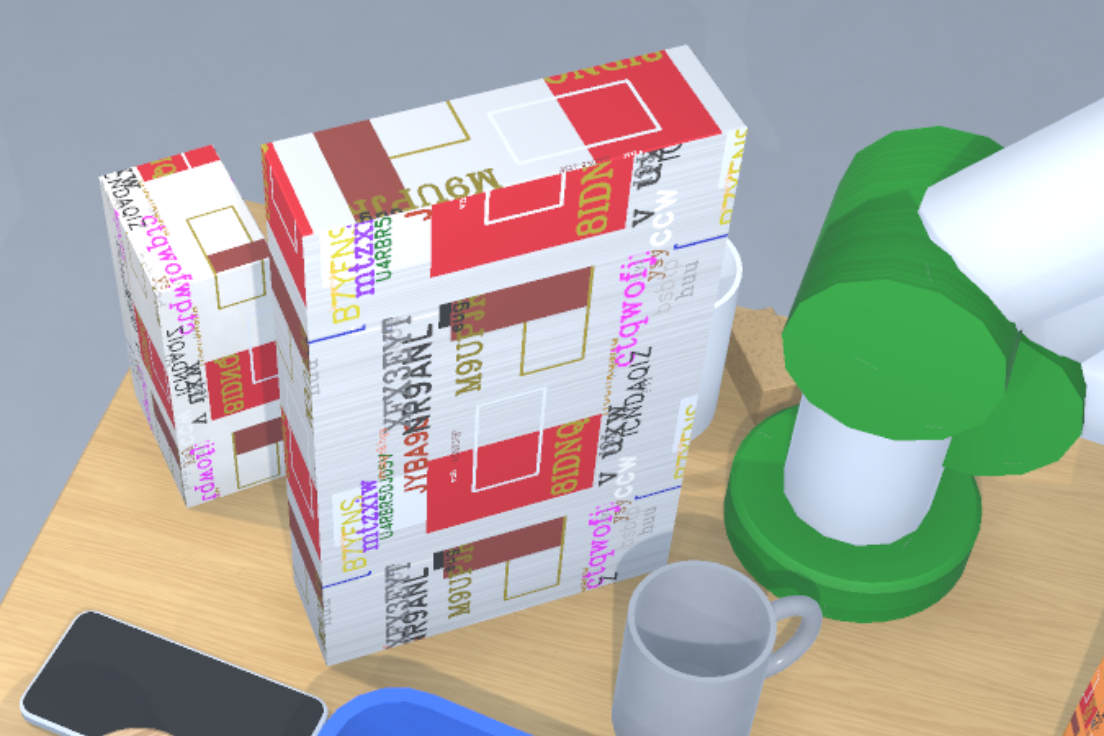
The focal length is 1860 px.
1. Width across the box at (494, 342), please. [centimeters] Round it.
20 centimetres wide.
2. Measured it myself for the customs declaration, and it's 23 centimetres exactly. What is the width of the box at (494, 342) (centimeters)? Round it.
23 centimetres
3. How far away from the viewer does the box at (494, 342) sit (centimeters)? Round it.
It's 93 centimetres away.
